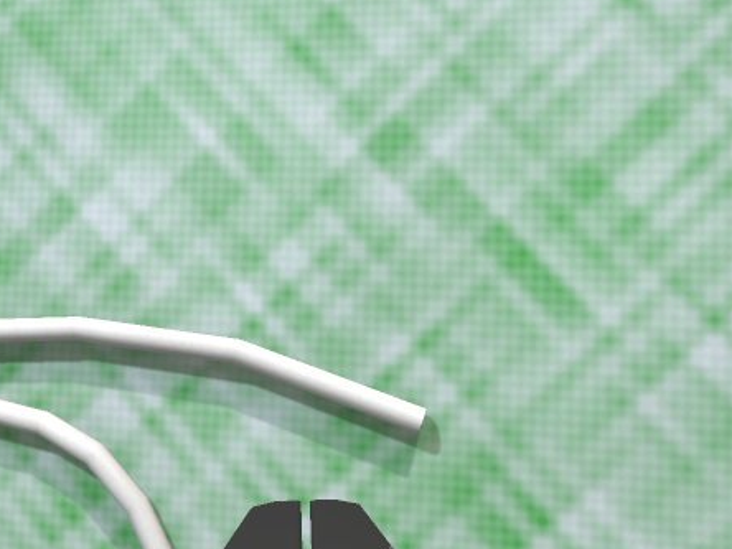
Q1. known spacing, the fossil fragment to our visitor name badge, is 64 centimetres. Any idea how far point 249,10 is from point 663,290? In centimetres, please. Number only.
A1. 7.8

